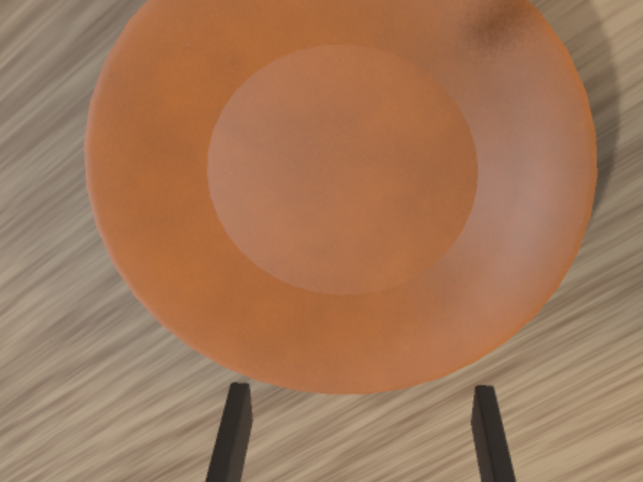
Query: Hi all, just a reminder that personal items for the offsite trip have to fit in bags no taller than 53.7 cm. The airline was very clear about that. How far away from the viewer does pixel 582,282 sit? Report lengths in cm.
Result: 27.8 centimeters
